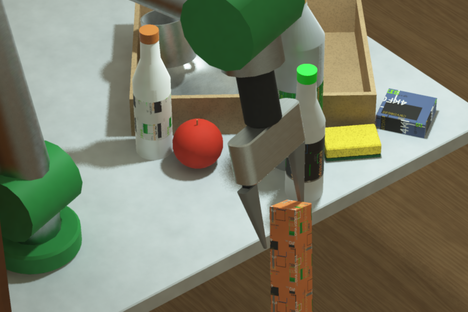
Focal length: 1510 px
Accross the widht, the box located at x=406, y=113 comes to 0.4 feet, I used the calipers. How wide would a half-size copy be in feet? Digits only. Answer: 0.2
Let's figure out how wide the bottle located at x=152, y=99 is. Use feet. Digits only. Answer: 0.3
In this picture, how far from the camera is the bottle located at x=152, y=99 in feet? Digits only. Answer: 10.7
